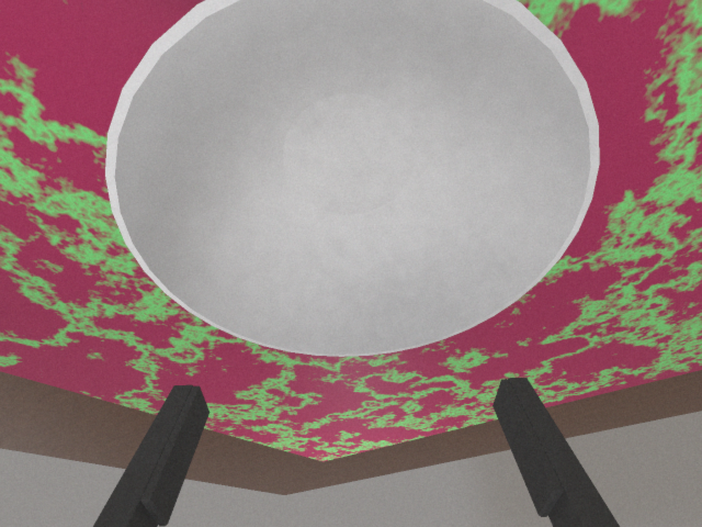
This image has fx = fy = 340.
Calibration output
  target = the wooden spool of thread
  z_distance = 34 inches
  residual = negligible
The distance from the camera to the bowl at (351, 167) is 8.2 inches.
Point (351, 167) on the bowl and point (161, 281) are 4.9 inches apart.
